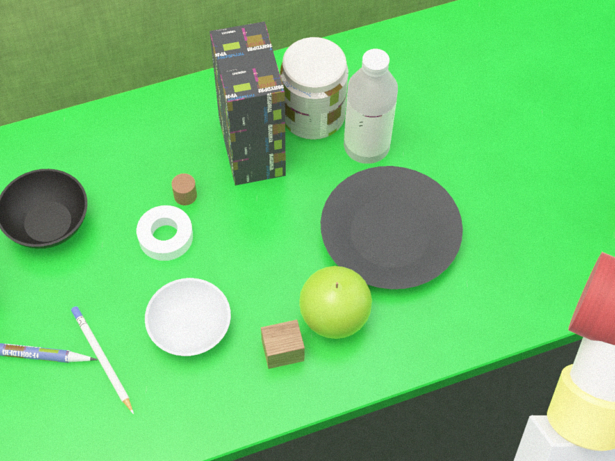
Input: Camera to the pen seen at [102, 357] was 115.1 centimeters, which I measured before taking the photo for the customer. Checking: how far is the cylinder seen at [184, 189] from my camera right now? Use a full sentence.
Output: The camera sees the cylinder seen at [184, 189] at a depth of 123.9 centimeters.
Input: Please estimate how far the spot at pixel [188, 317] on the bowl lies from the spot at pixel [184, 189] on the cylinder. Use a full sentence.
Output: Going straight from the spot at pixel [188, 317] on the bowl to the spot at pixel [184, 189] on the cylinder covers 16 centimeters.
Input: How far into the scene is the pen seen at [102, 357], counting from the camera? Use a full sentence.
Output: The pen seen at [102, 357] is at a depth of 115.1 centimeters.
